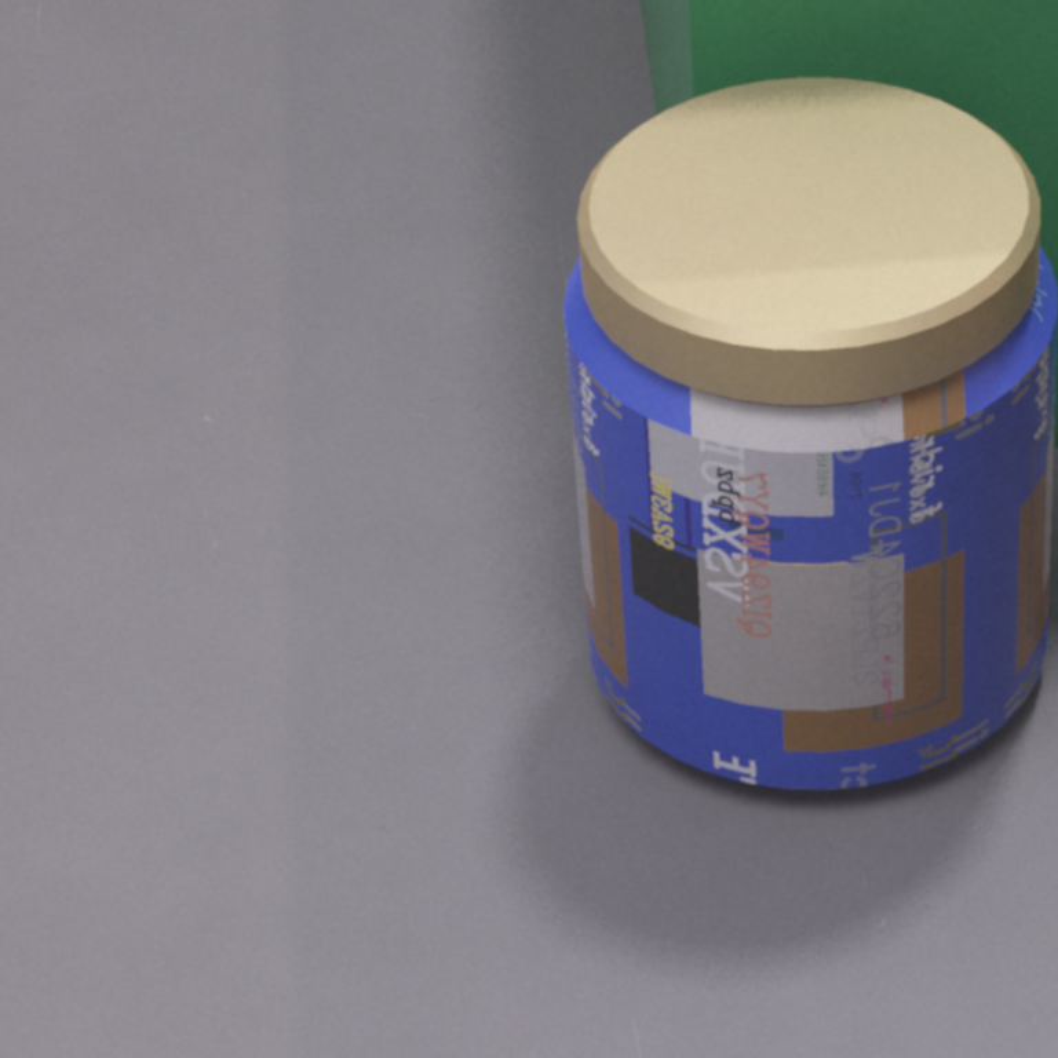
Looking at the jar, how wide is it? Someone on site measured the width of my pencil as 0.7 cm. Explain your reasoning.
Depth: about 63.3 cm
Opposite edges: (573, 434), (1053, 434)
Size in pixels = 1053 - 573 = 480 px
Focal length: about 3790 px
Physical size = depth * size in pixels / focal length = 63.3 * 480 / 3790 = 8.0 cm
